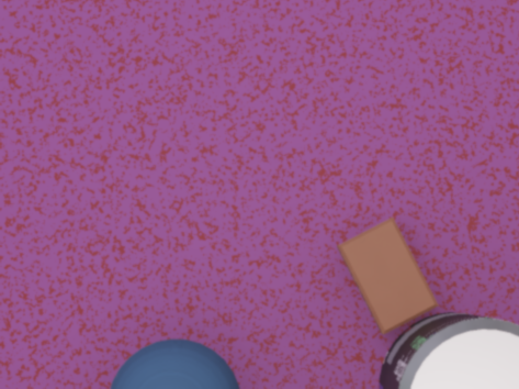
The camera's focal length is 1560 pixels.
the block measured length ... 4.3 cm
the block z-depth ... 67.9 cm
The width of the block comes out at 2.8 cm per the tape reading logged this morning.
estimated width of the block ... 2.8 cm
